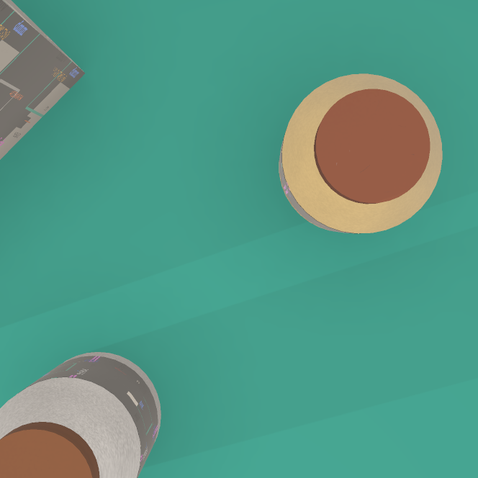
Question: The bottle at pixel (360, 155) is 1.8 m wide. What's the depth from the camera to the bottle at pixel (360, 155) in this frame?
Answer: 13.7 inches

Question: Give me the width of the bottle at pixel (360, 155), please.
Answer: Roughly 1.8 inches. The 1.8 m figure must have the wrong number or unit.

